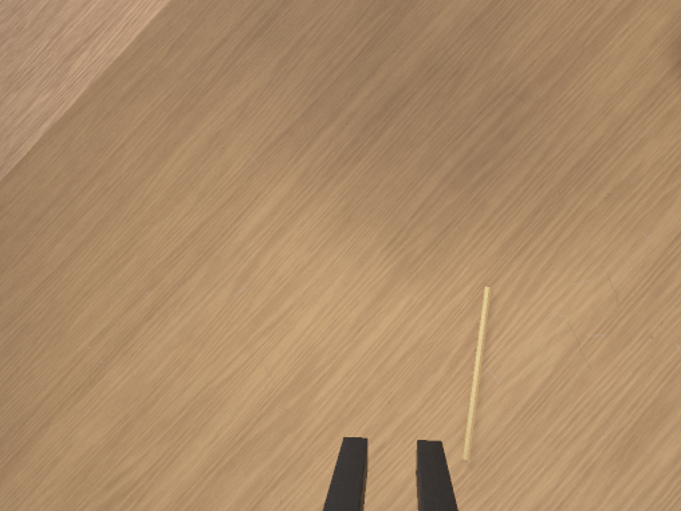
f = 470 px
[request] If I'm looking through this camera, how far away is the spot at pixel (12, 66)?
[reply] Approximately 196.2 cm.
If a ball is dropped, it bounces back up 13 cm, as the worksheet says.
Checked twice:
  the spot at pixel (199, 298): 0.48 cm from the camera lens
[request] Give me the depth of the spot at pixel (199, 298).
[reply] About 31.2 cm, going by the photo. Is 0.48 cm a typo?
